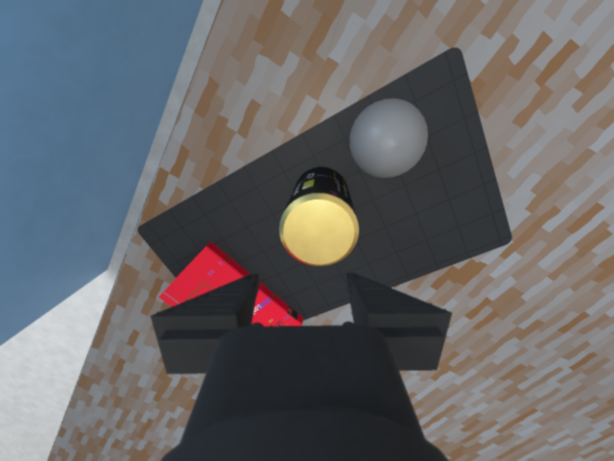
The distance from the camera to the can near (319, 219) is 21.2cm.
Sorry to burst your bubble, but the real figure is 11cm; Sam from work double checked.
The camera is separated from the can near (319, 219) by 11cm.
